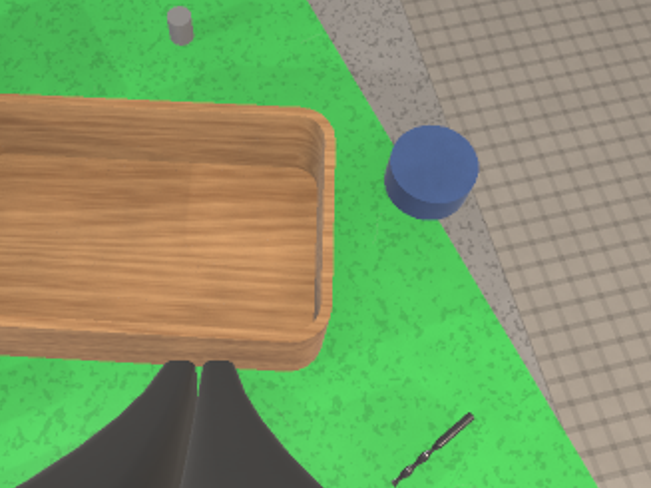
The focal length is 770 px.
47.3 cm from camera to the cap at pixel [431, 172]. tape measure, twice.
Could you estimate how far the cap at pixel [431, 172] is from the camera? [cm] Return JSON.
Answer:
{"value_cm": 47.3}
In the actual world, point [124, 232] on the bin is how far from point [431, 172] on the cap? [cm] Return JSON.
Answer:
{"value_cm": 19}
